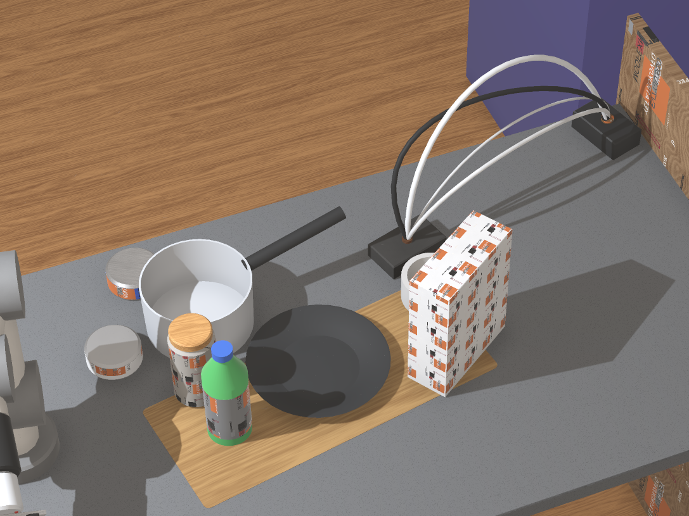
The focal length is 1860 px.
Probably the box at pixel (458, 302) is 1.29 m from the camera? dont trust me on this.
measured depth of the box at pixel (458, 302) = 2.61 m
